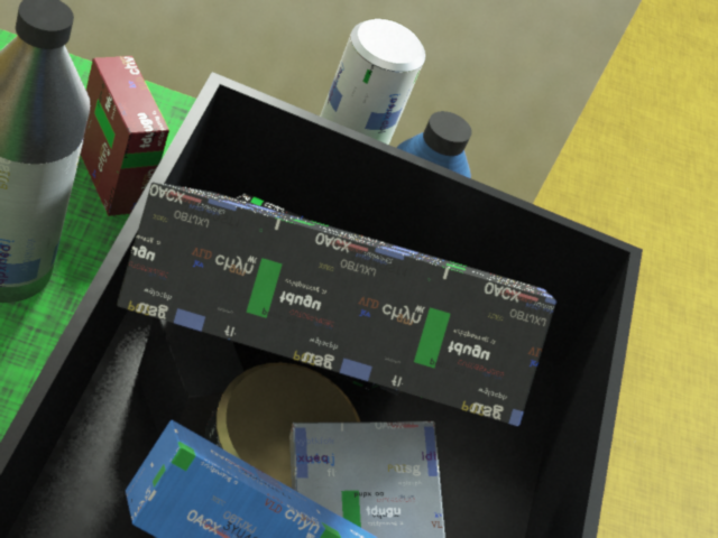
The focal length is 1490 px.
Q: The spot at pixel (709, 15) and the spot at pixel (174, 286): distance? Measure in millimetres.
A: 2195mm
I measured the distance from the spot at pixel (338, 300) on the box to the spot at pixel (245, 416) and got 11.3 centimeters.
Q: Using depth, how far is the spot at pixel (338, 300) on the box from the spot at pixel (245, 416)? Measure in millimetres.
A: 113mm
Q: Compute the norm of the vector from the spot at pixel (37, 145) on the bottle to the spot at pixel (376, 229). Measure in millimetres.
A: 253mm
